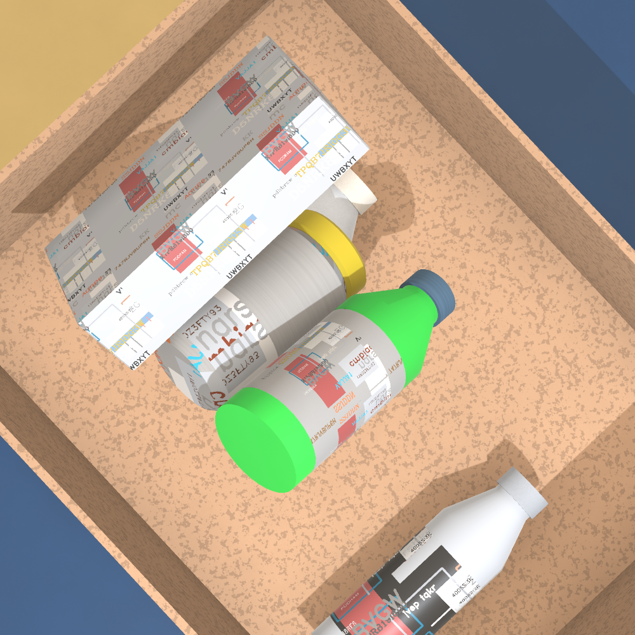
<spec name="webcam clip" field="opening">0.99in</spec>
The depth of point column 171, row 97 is 44.9in.
